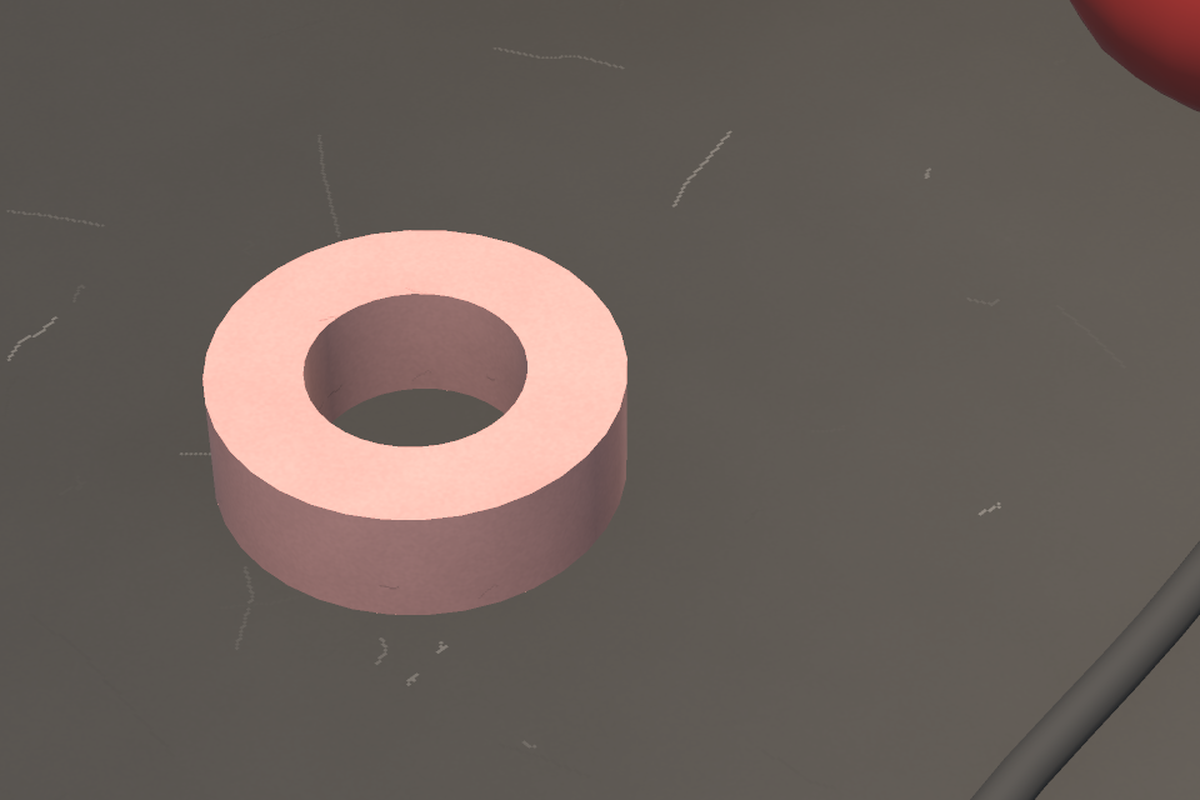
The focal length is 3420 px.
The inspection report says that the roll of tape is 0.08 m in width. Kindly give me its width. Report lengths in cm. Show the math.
Real size = 8.0 cm (your figure)
So the width is 8.0 cm.
